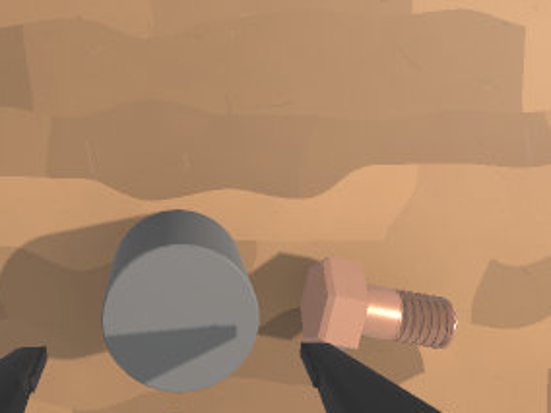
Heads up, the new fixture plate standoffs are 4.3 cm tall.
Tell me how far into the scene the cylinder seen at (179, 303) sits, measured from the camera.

Estimated at 18.9 cm.

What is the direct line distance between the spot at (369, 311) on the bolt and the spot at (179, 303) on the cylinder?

I'd say 7.4 cm.

